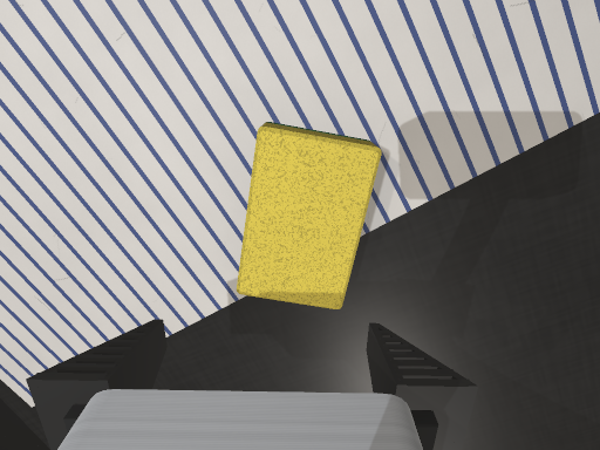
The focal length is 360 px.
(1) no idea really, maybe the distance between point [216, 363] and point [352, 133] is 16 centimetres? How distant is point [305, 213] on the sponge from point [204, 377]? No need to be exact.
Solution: 17 centimetres.
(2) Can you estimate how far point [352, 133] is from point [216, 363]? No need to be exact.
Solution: 19 centimetres.
